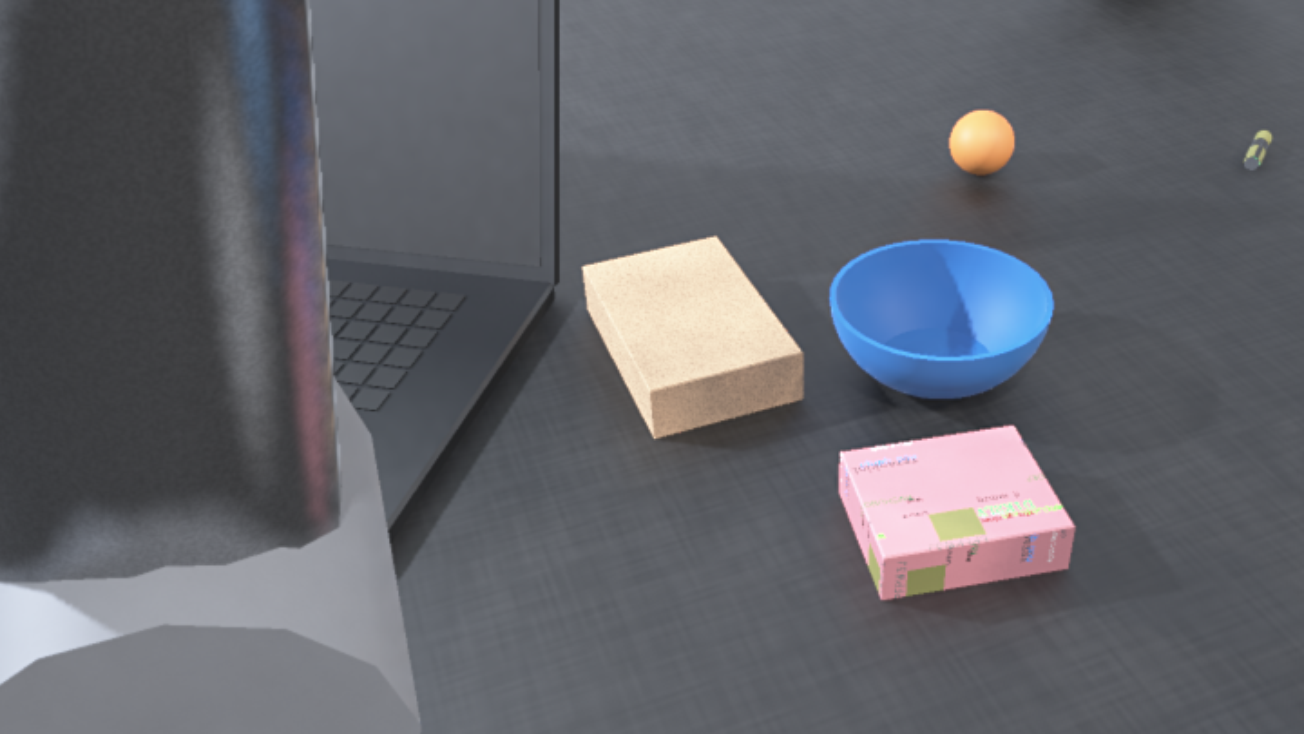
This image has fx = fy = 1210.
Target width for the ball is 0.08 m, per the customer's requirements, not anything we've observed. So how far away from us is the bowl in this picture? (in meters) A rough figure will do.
0.68
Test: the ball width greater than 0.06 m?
No
